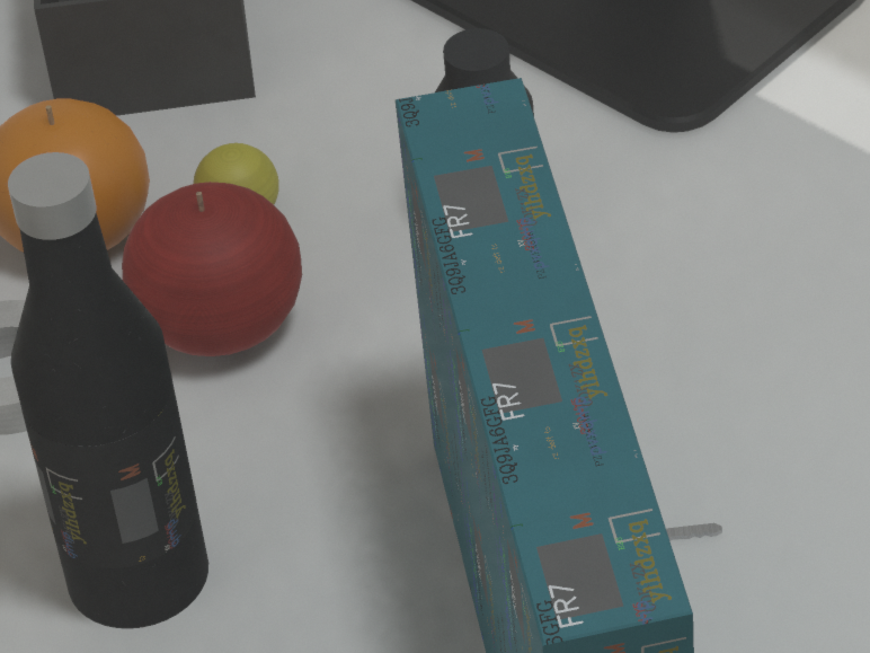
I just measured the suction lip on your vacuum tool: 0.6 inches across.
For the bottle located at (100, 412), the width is 2.3 inches.
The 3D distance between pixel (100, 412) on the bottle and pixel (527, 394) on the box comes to 7.8 inches.
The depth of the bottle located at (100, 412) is 44.6 inches.
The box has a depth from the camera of 41 inches.
